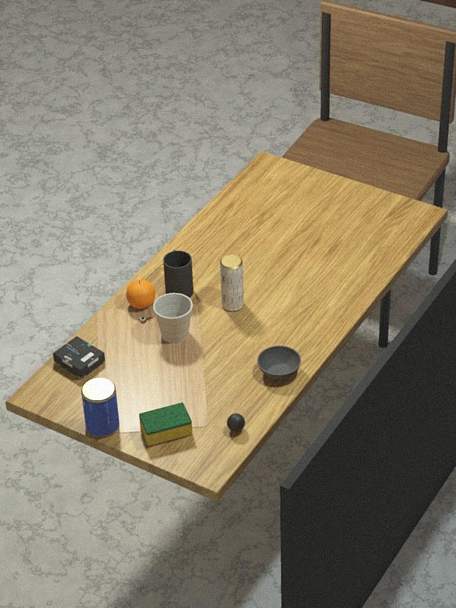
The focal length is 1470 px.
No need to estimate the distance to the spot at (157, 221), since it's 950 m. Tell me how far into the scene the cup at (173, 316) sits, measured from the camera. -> ~3.42 m
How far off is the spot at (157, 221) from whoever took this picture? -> It looks closer to 4.83 m, so I'd double-check that 950 m.
